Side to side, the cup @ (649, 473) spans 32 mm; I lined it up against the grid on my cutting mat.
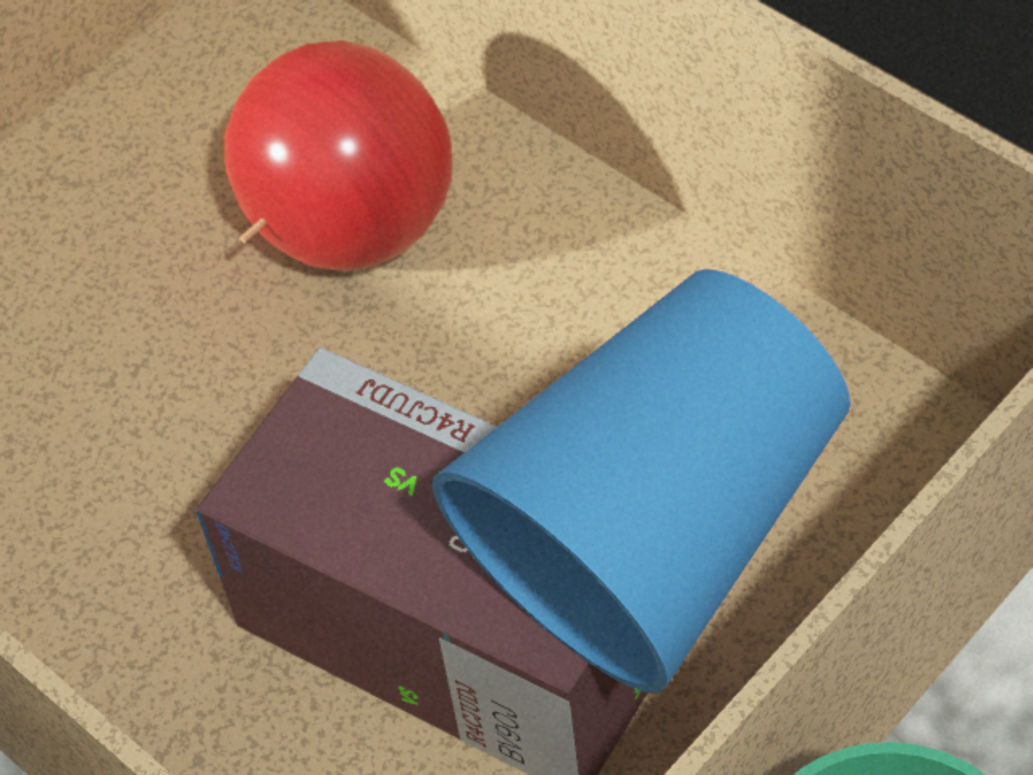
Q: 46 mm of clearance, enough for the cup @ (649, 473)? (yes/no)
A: yes
